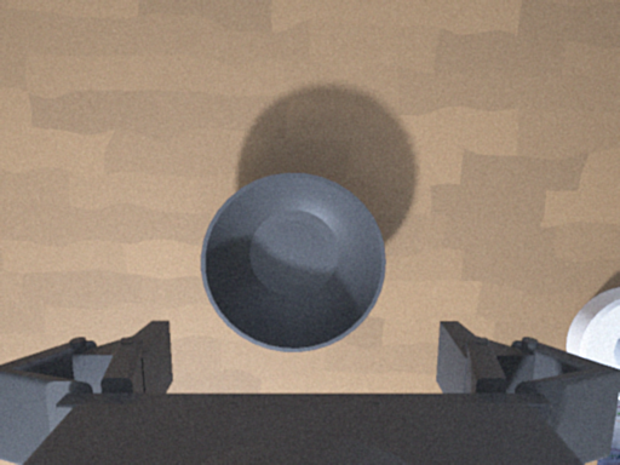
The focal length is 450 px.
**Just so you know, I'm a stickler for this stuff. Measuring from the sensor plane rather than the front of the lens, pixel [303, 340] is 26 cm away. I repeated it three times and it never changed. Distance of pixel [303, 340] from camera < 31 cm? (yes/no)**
Yes.

